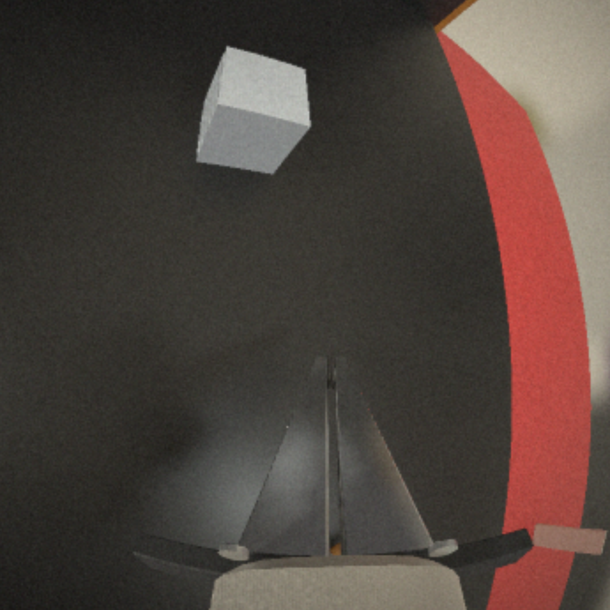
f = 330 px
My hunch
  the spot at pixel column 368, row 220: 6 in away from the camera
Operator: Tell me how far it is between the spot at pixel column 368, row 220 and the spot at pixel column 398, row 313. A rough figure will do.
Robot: 2 in.
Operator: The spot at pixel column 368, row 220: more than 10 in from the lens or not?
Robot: No.
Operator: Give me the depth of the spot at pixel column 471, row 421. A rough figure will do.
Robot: 8 in.
